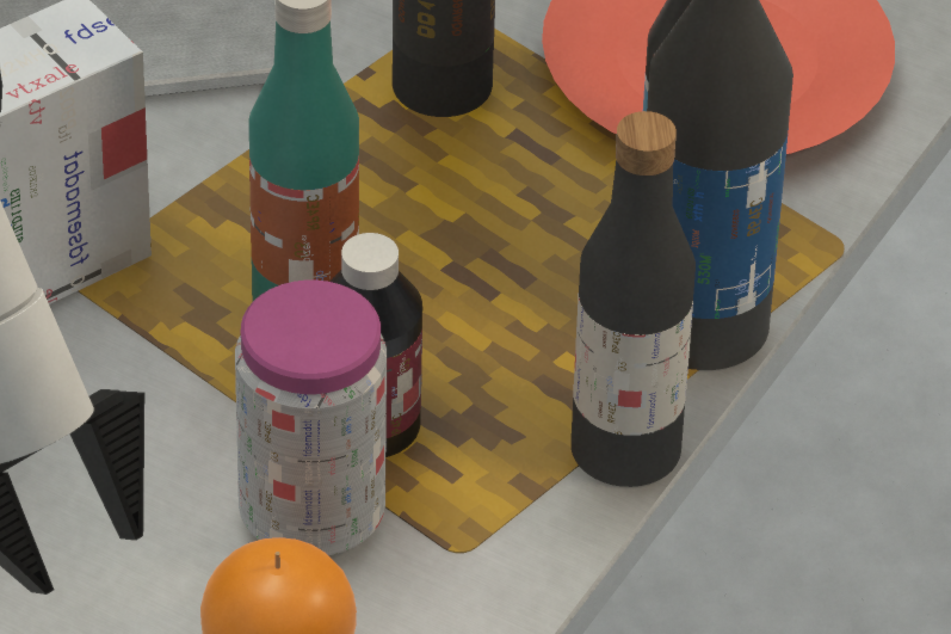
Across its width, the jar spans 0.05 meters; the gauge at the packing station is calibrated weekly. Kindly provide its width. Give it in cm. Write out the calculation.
True span ≈ 5.0 cm (as stated)
No estimate is needed, so the answer is 5.0 cm.
